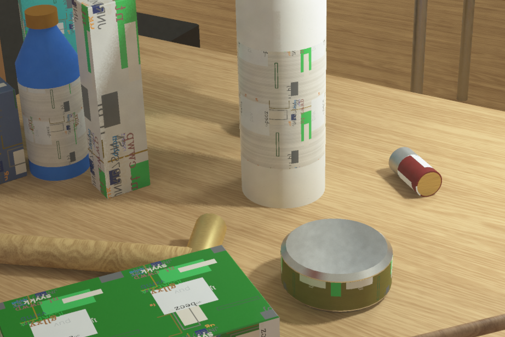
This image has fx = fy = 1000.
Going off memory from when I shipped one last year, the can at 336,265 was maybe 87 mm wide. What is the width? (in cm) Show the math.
Depth ≈ 75.5 cm
Opposite edges: (281, 265), (392, 265)
Apparent size = 392 - 281 = 111 px
Physical size = depth * apparent size / focal length = 75.5 * 111 / 1000 = 8.4 cm
